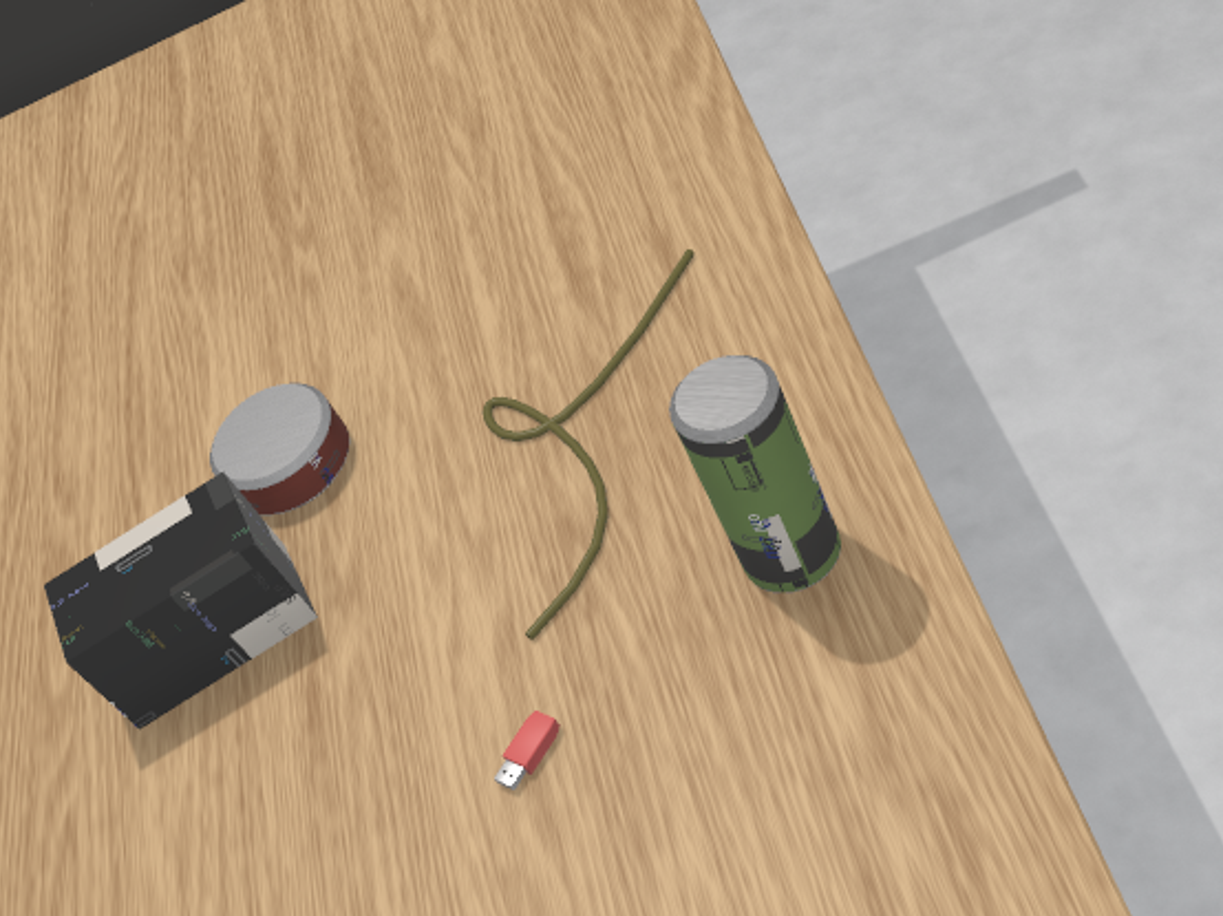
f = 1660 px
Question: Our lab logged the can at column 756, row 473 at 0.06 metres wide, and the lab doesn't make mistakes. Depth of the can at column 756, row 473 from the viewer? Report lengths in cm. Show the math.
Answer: True span ≈ 6.0 cm (your figure)
Edge pixels: (708, 498), (804, 452)
Apparent span = sqrt((804 - 708)^2 + (498 - 452)^2) = 106 px
Depth = focal length * true span / apparent span = 1660 * 6.0 / 106 = 94.0 cm
